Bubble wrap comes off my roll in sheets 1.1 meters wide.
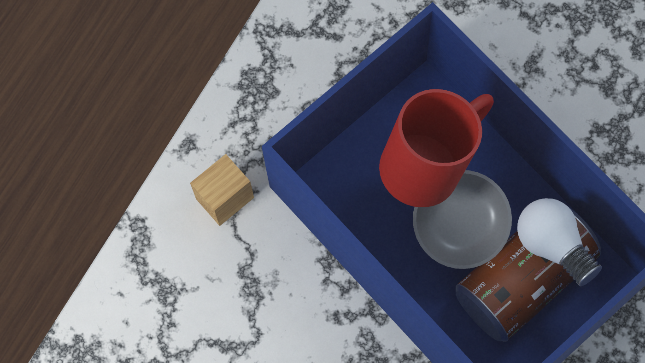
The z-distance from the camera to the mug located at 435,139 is 1.29 meters.
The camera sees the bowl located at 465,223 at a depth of 1.31 meters.
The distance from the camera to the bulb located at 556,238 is 1.23 meters.
